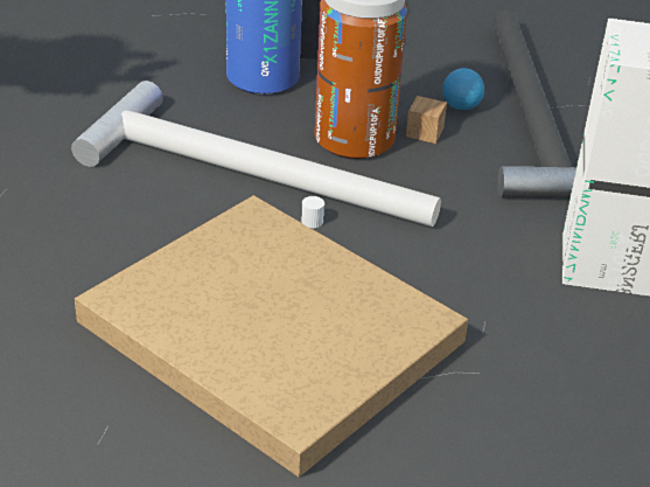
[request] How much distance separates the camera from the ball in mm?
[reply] 1133 mm.
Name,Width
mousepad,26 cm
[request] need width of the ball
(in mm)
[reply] 39 mm.
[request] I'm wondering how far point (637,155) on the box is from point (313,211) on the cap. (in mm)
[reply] 268 mm.
